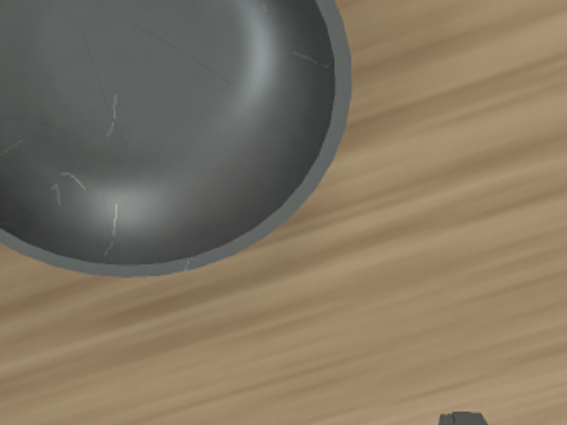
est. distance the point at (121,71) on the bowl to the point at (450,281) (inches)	3.5
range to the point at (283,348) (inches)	11.3
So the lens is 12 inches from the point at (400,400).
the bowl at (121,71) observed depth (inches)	9.7
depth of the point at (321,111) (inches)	9.4
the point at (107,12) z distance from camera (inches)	9.4
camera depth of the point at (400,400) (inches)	12
